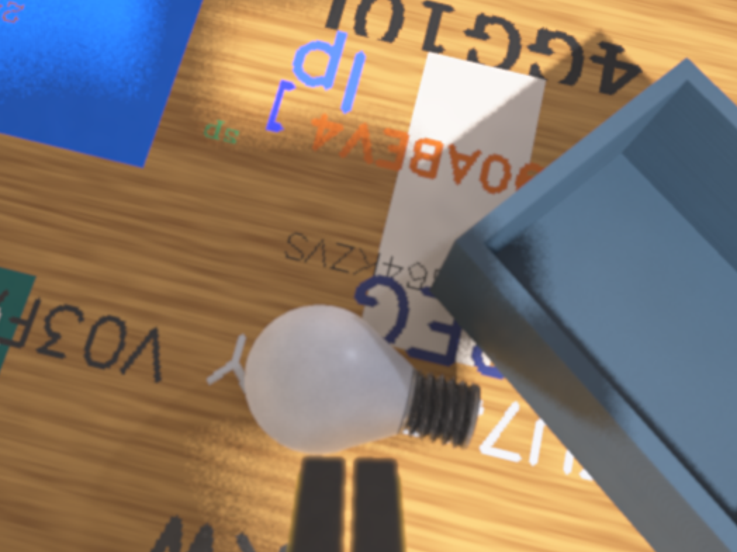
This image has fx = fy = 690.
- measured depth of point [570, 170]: 13.1cm
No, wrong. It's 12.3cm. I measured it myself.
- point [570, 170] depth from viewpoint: 12.3cm
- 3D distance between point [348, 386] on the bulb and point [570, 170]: 5.4cm
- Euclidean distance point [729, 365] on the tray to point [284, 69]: 11.8cm
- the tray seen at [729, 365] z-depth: 14.6cm
